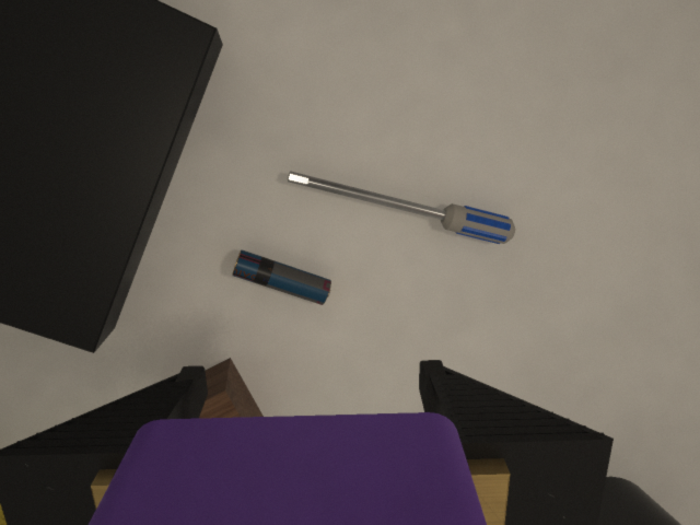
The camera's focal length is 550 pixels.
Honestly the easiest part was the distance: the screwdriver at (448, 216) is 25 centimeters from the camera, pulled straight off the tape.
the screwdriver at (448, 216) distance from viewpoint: 25 centimeters
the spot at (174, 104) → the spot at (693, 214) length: 25 centimeters
